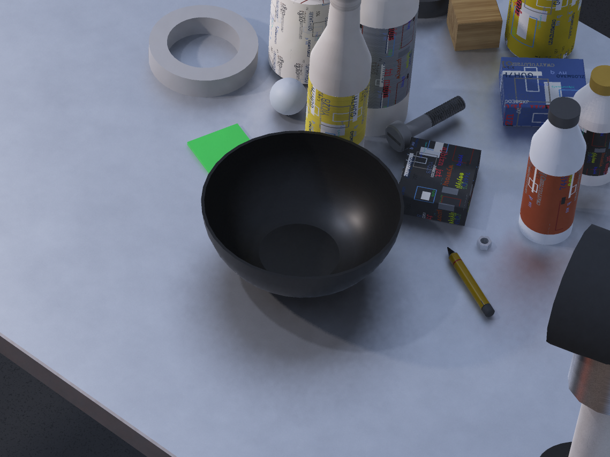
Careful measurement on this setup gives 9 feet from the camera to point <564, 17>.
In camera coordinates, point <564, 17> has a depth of 9 feet.
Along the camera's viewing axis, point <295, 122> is 9 feet out.
